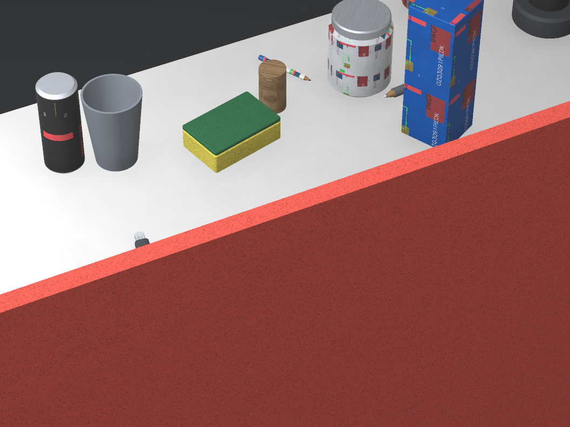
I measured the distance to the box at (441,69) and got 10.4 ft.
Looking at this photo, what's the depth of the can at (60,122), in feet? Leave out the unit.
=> 10.4
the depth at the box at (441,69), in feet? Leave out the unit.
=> 10.4
